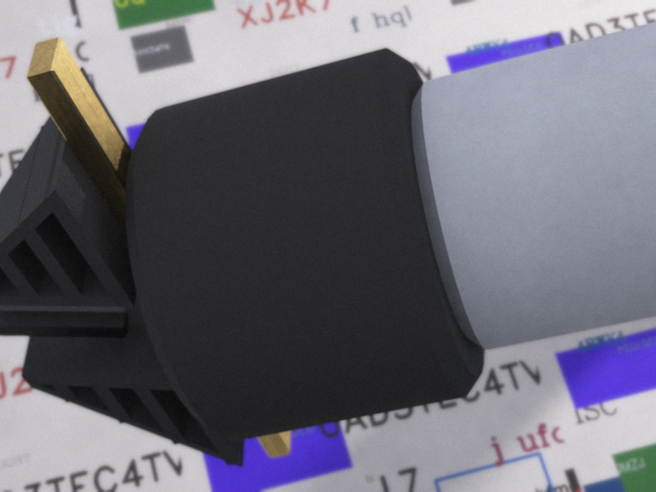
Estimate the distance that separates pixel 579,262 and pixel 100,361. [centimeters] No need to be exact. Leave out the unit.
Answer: 12
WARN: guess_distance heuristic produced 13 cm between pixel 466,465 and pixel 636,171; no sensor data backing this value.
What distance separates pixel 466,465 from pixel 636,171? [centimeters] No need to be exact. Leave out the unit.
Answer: 46
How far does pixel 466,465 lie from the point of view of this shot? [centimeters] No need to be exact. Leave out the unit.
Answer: 68
